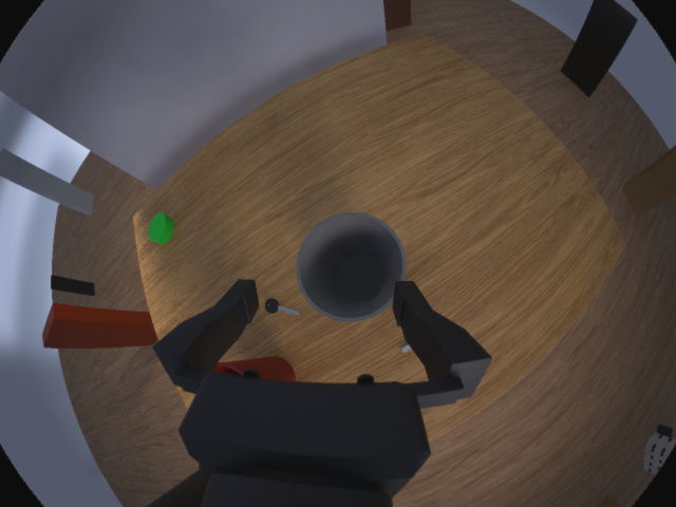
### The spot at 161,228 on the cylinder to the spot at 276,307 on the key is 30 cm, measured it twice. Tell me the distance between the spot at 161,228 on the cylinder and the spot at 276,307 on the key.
30 cm

